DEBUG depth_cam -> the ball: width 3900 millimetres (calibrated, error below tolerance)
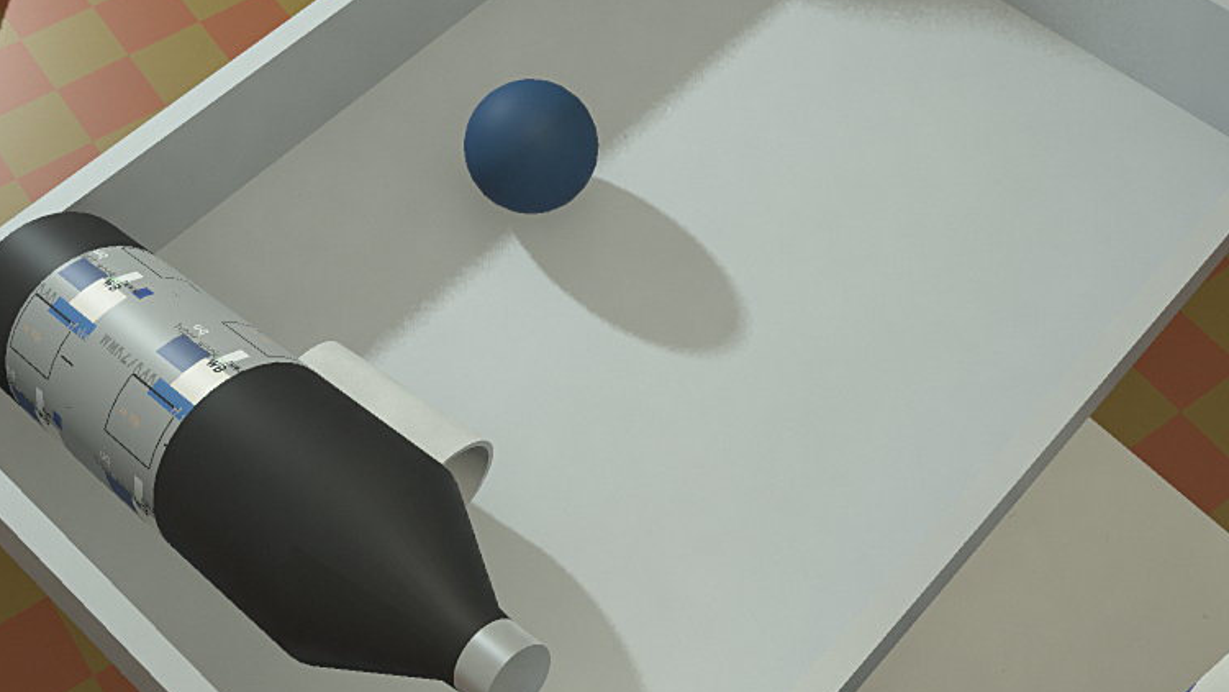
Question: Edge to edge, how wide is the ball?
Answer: Roughly 64 millimetres. The 3900 millimetres figure must have the wrong number or unit.

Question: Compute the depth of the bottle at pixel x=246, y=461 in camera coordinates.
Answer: 565 millimetres

